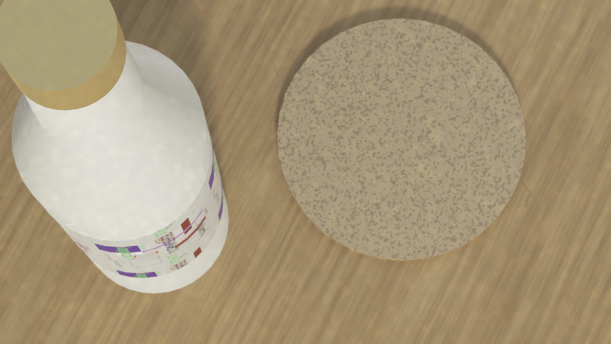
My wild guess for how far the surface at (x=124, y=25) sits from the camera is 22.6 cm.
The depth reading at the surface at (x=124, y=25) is 56.8 cm.
